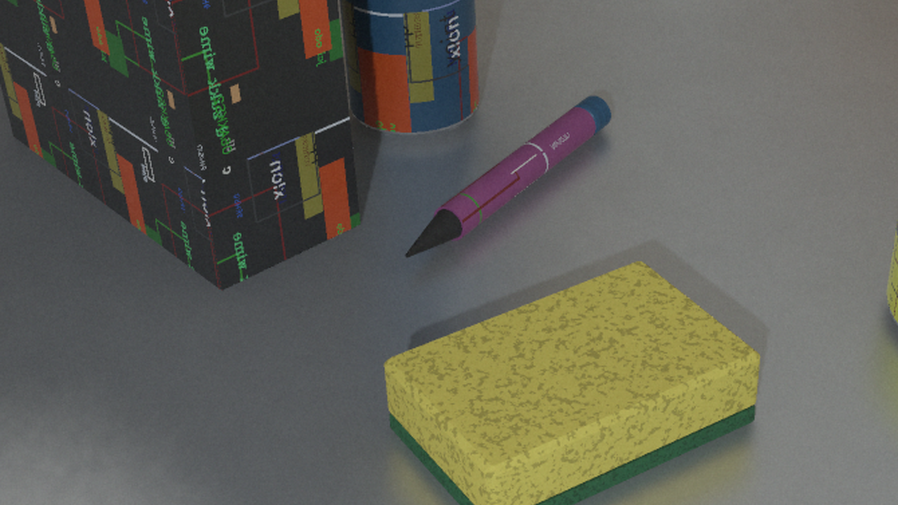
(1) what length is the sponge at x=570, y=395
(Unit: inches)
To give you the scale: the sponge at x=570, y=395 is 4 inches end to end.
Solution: 4
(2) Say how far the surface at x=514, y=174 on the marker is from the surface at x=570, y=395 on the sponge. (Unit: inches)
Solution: 6
